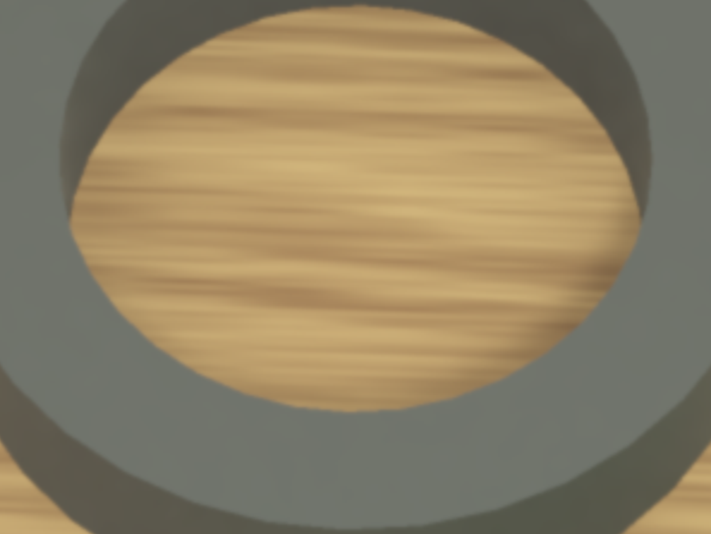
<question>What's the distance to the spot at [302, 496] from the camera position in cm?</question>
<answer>Approx. 67.9 cm</answer>
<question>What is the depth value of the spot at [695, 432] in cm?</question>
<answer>Approx. 70.1 cm</answer>
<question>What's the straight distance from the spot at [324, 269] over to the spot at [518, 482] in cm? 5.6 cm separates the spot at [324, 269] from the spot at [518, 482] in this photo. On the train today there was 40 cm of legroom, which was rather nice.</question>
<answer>5.6 cm</answer>
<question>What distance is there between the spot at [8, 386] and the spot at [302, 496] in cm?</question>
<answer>Approx. 4.1 cm</answer>
